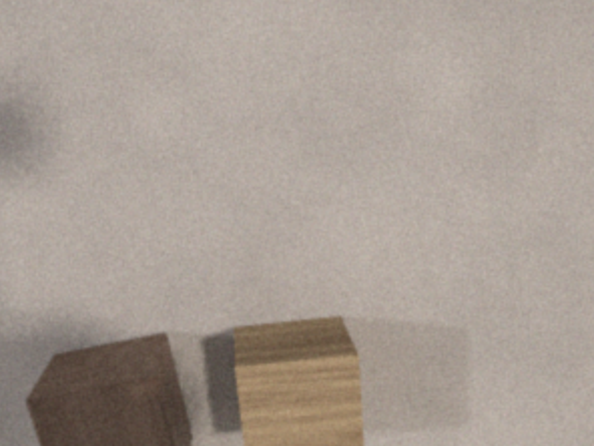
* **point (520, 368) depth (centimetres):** 29
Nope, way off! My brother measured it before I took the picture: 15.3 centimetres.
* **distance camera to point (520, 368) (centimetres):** 15.3
